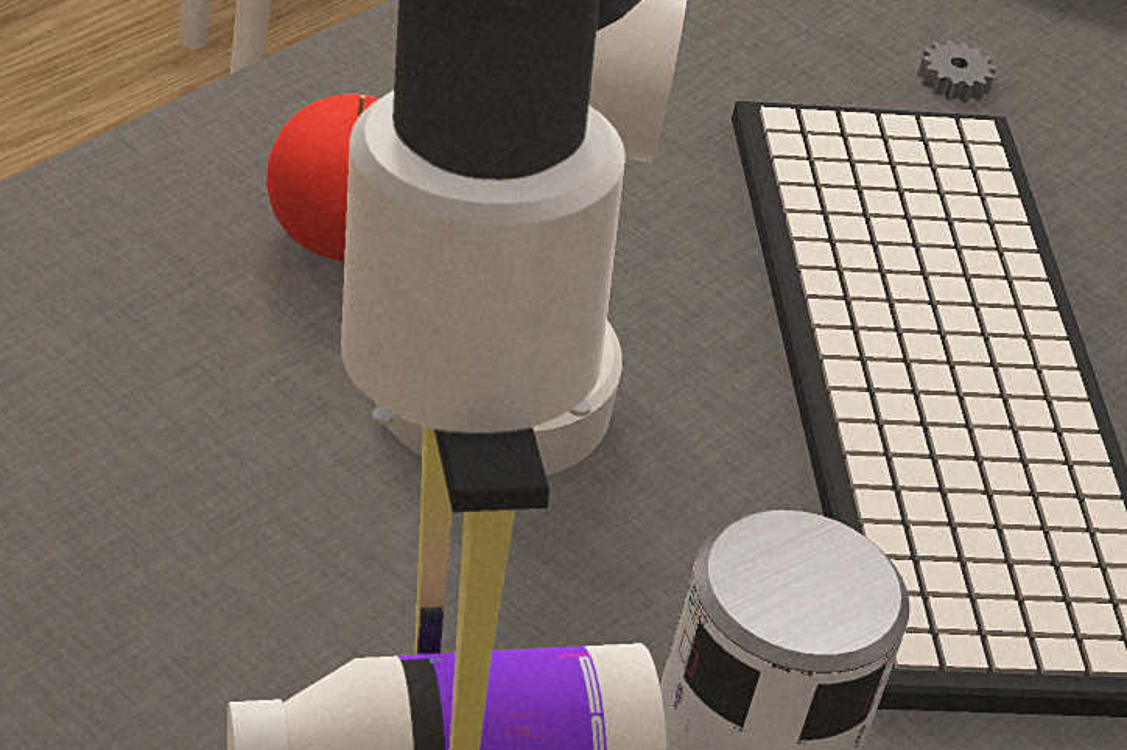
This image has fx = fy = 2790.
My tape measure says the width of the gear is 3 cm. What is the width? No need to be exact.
3 cm
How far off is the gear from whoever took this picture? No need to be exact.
Approximately 116 cm
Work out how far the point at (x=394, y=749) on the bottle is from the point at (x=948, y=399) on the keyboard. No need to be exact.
Approximately 47 cm
